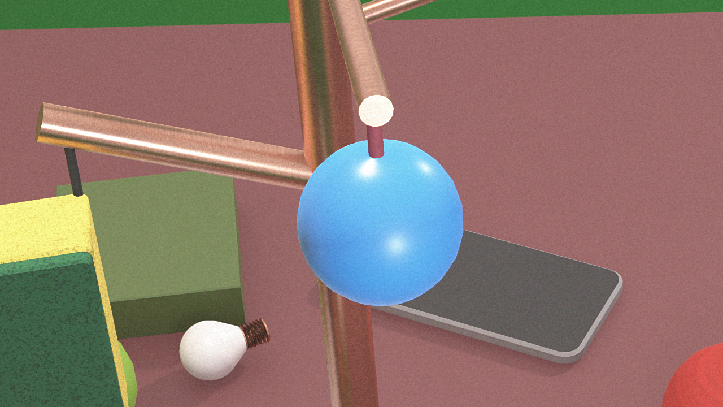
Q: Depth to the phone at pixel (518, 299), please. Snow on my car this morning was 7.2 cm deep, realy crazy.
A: I'd estimate 108.8 cm.
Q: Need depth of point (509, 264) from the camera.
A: Estimated at 111.1 cm.
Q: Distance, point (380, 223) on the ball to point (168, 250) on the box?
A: I get 65.7 cm.
